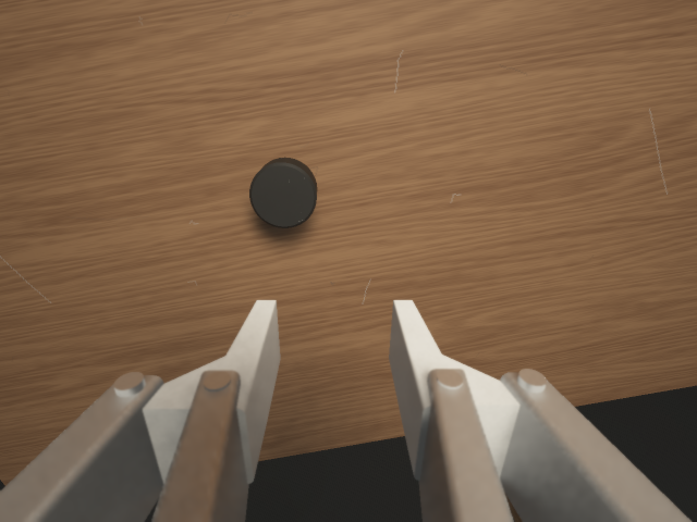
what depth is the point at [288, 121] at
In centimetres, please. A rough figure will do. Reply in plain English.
That's 20 cm.

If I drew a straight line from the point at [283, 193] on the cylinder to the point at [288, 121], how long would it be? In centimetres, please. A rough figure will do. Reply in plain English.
Approximately 4 cm.

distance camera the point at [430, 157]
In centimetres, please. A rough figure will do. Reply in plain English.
Its depth is about 21 cm.

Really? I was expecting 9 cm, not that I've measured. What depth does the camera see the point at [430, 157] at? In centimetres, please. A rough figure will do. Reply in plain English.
I'd say 21 cm.

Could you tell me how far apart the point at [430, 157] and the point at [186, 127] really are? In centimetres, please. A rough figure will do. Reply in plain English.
Just about 13 cm.

